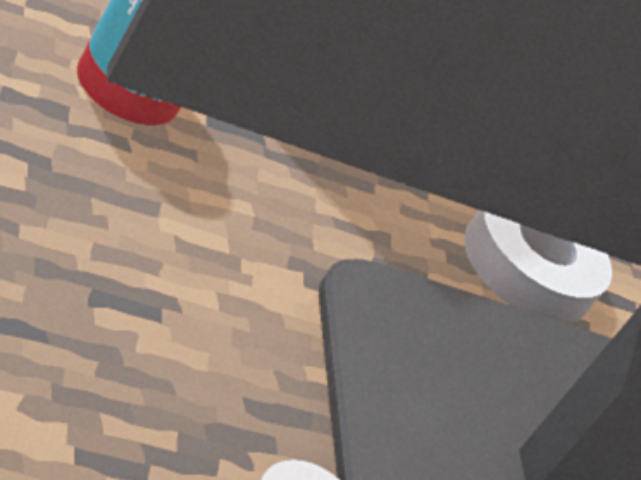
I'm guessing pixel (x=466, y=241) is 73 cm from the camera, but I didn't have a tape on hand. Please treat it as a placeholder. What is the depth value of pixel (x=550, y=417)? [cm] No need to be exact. 69 cm
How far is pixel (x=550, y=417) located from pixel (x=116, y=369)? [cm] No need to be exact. 17 cm
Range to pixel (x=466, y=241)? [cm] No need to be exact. 81 cm
